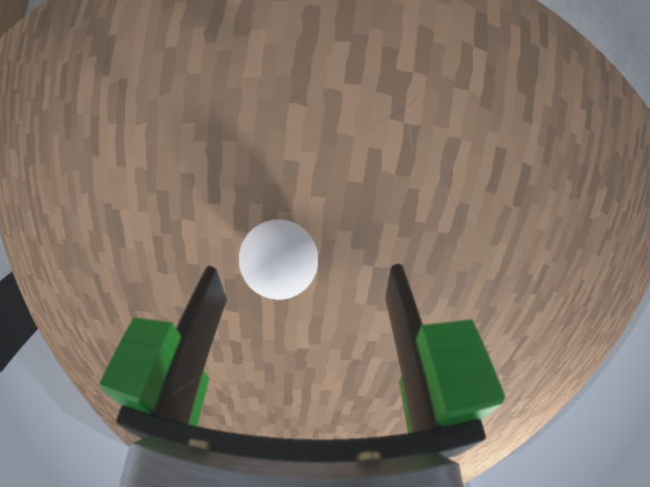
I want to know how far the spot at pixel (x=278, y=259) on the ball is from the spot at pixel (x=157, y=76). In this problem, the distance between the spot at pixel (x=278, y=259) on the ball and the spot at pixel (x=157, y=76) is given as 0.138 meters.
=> 0.138 meters
